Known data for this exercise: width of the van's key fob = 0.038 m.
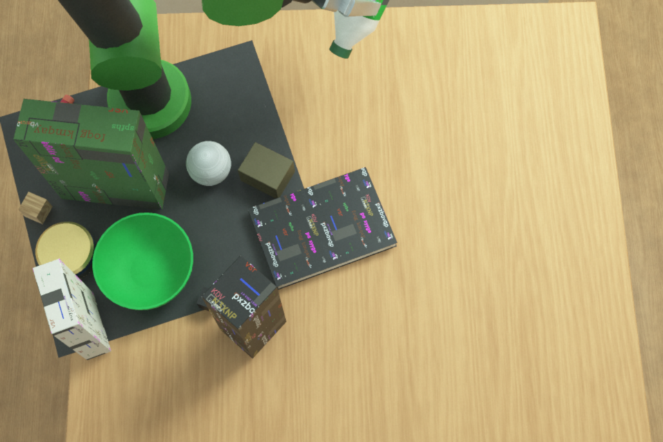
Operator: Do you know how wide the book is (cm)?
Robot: 13 cm
